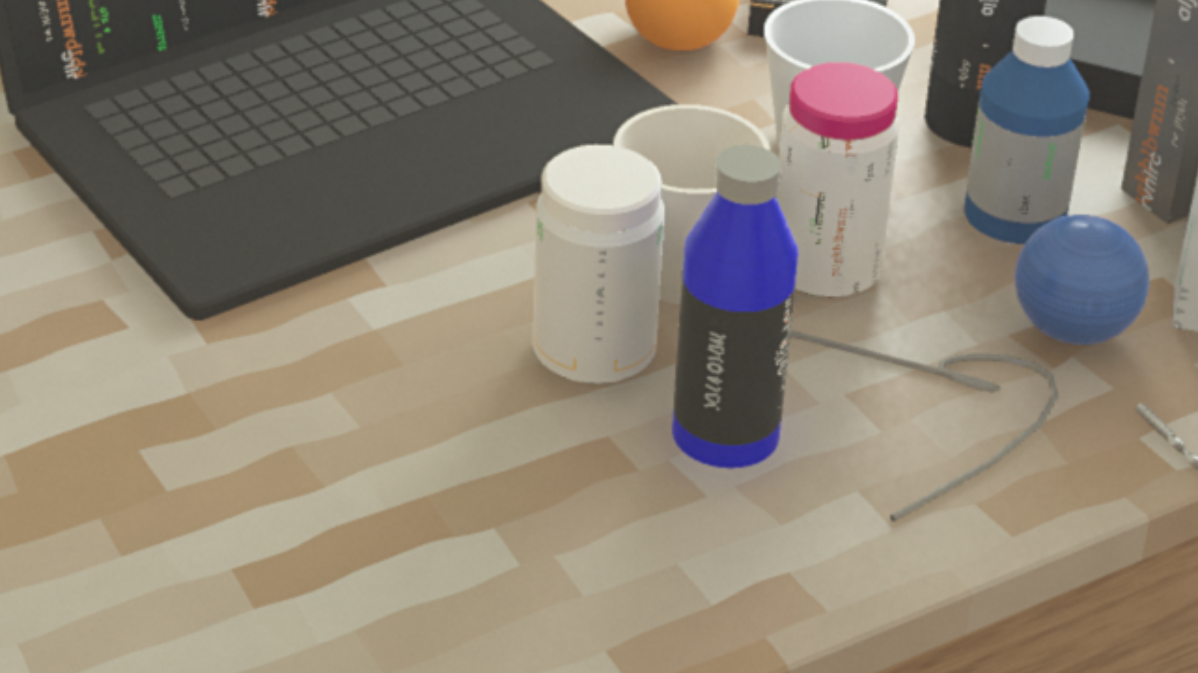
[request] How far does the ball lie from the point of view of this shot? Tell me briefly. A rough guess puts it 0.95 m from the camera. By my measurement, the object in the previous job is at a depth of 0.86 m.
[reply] Approximately 1.26 m.
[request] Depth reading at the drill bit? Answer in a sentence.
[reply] I'd estimate 1.23 m.
